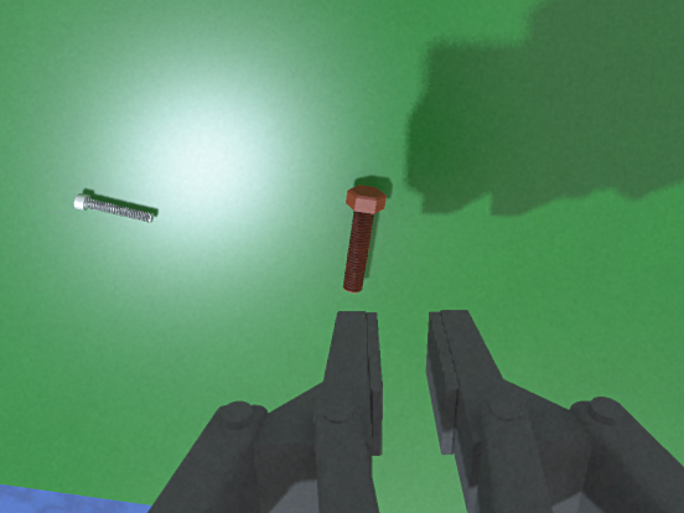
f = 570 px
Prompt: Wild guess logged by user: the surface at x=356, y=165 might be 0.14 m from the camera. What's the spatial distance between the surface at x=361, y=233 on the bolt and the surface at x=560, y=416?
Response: 0.081 m or so.

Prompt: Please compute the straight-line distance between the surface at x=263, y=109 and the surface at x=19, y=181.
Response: About 0.075 m apart.

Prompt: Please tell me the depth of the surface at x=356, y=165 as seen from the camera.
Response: It's about 0.155 m away.

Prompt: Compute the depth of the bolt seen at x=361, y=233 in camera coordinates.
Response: The bolt seen at x=361, y=233 sits about 0.157 m away.

